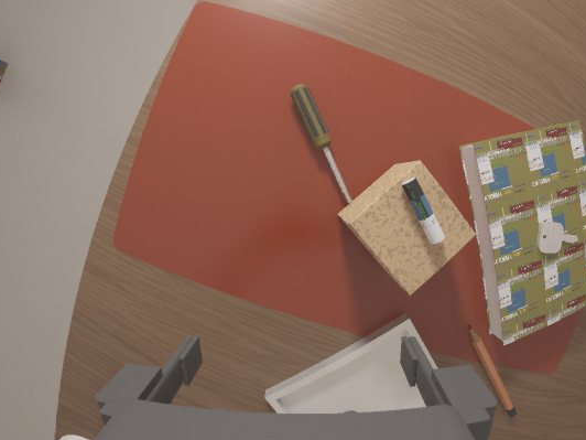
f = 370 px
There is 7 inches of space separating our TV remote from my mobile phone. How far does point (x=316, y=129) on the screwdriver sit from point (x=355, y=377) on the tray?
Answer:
approx 9 inches
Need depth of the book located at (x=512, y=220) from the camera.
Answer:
Depth: 10 inches.
